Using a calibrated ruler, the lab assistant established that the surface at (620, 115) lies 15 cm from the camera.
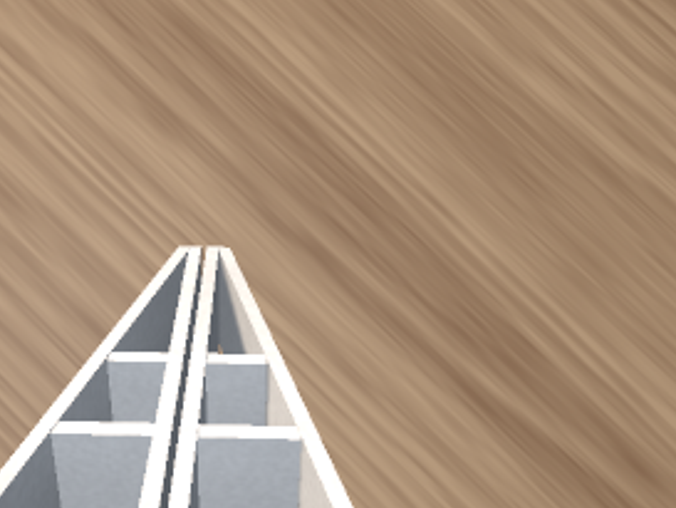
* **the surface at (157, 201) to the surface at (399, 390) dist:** 5 cm
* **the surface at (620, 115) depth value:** 15 cm
